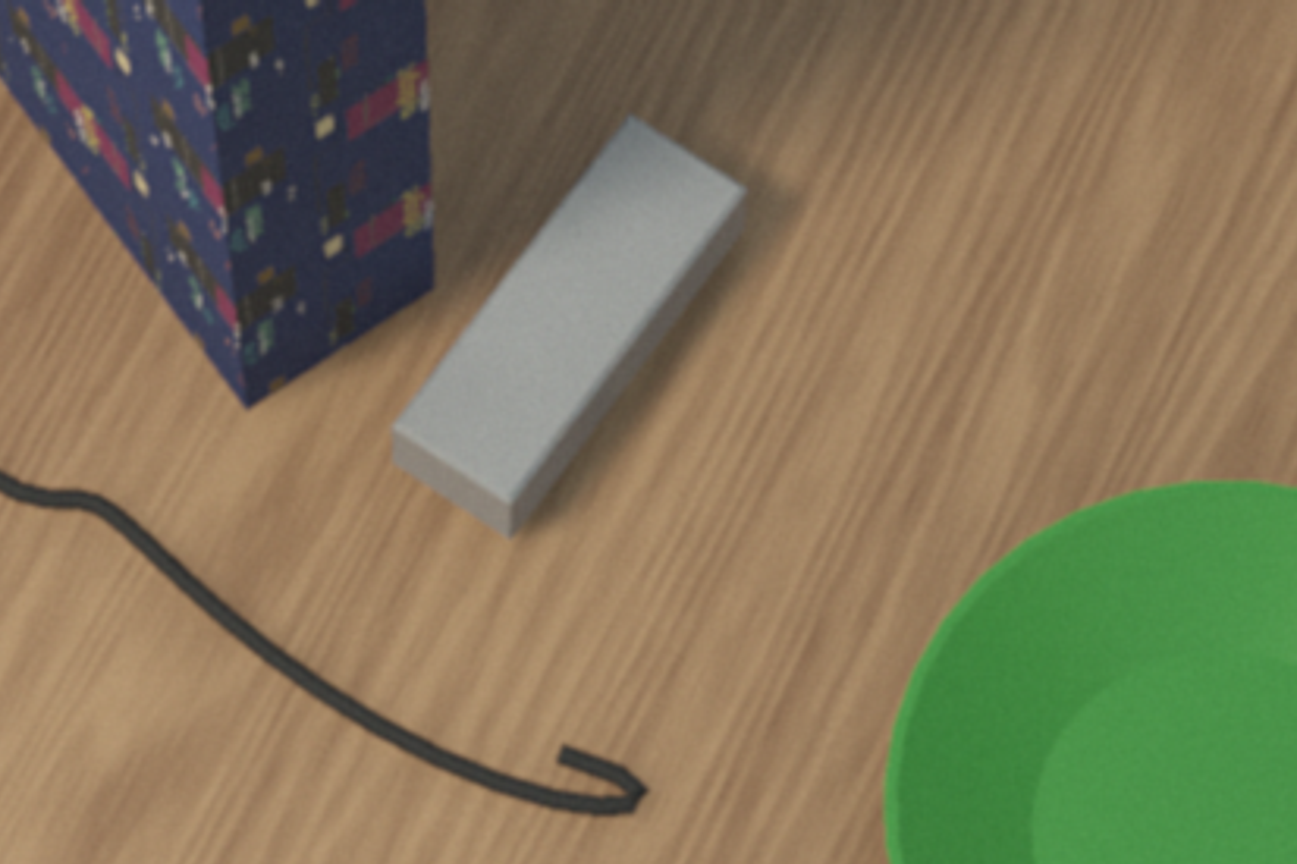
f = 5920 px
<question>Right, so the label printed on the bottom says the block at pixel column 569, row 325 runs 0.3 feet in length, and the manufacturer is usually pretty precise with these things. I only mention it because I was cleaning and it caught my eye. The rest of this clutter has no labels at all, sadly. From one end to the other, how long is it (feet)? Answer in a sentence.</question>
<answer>The overall length of the block at pixel column 569, row 325 works out to 0.3 feet.</answer>
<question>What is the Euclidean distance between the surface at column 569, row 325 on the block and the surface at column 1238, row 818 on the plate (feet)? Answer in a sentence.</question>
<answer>Between the surface at column 569, row 325 on the block and the surface at column 1238, row 818 on the plate, the distance is 0.6 feet.</answer>
